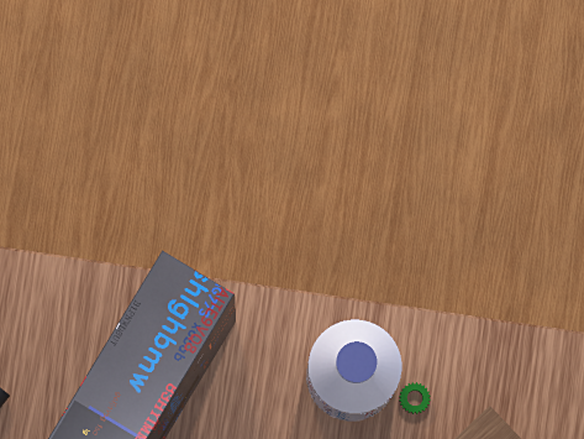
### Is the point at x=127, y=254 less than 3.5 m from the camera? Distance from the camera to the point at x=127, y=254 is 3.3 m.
yes

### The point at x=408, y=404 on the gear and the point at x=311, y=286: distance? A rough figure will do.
0.7 m

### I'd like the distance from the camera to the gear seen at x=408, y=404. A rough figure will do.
2.6 m

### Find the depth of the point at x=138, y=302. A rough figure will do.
2.4 m

